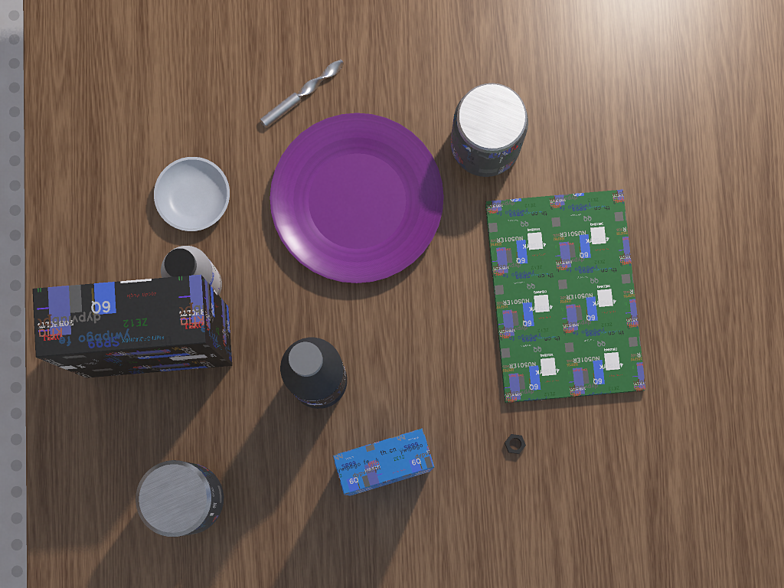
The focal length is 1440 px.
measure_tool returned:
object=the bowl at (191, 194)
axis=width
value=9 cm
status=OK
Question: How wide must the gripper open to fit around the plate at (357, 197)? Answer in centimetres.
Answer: ~21 cm

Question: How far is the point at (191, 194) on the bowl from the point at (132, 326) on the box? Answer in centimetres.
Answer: ~31 cm

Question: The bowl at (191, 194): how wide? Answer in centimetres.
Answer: 9 cm

